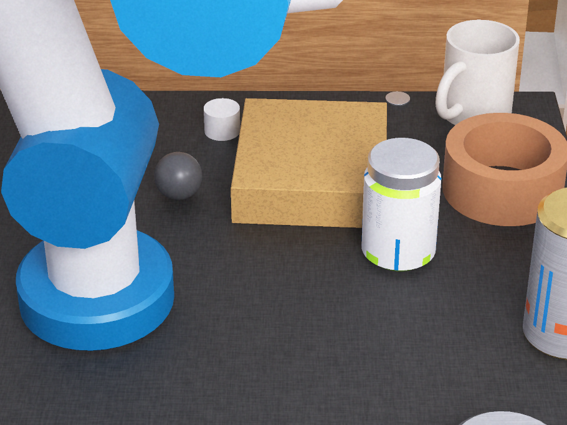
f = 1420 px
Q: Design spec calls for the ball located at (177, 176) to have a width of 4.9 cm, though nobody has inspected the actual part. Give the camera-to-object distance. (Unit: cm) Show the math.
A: True size ≈ 4.2 cm
Endpoints: (154, 176), (202, 176)
Size in the image = 202 − 154 = 48 px
Distance = focal length × true size / size in the image = 1420 × 4.2 / 48 = 124.2 cm
